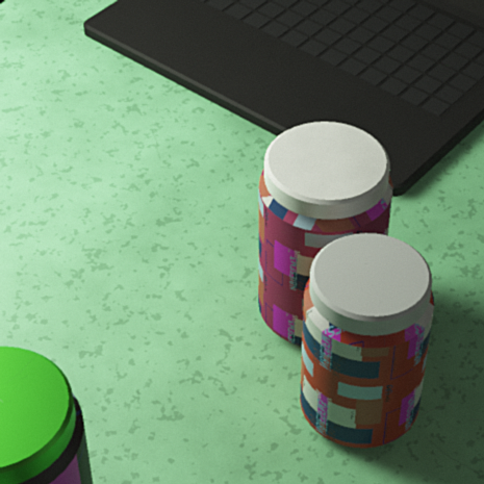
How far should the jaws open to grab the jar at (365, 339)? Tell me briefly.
The true width of the jar at (365, 339) is 2.7 in.

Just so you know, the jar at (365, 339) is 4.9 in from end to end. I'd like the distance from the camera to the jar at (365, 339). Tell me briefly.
The depth of the jar at (365, 339) is 26.8 in.

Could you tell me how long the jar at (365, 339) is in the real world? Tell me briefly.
The true length of the jar at (365, 339), not its pixel size, is 4.9 in.

